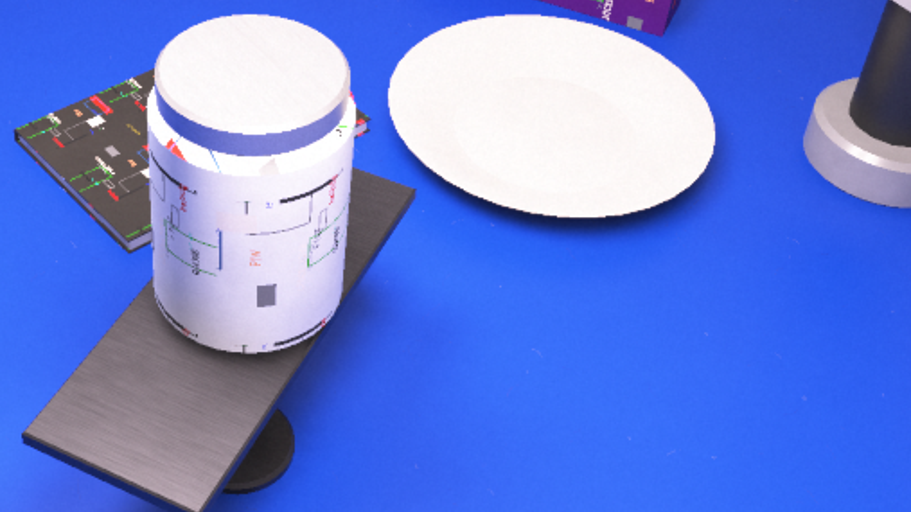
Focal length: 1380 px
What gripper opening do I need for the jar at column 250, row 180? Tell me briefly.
The jar at column 250, row 180 measures 0.08 meters across.
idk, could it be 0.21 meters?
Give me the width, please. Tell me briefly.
The true width of the jar at column 250, row 180 is 0.08 meters.
